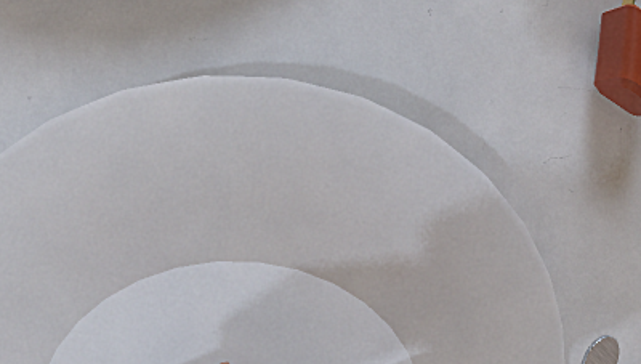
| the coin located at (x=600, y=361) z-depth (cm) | 17.5 |
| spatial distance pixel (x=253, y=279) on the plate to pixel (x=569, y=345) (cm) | 13.5 |
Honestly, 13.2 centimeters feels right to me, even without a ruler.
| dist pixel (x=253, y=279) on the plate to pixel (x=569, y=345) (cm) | 13.5 |
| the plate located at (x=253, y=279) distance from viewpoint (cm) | 13.9 |
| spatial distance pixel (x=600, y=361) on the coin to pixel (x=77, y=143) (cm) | 21.6 |
